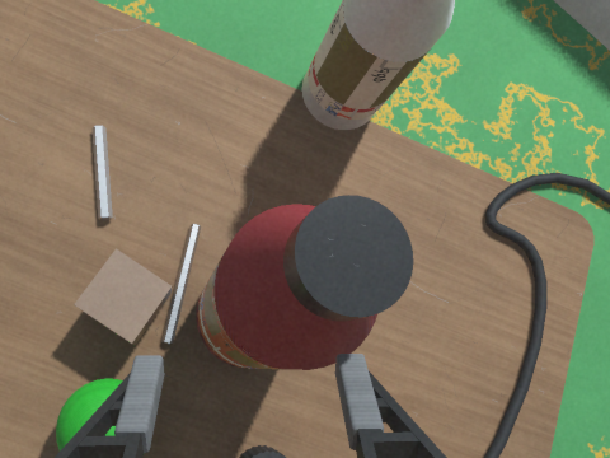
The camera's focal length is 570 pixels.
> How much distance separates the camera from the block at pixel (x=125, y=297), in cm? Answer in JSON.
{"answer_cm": 26.1}
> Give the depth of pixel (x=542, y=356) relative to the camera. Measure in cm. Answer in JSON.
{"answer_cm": 34.1}
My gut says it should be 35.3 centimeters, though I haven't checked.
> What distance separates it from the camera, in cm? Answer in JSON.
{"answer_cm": 34.1}
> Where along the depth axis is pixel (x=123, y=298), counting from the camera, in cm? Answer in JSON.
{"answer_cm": 26}
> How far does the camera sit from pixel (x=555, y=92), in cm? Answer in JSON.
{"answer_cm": 38.8}
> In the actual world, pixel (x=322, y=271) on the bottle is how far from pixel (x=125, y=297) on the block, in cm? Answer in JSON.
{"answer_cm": 15.4}
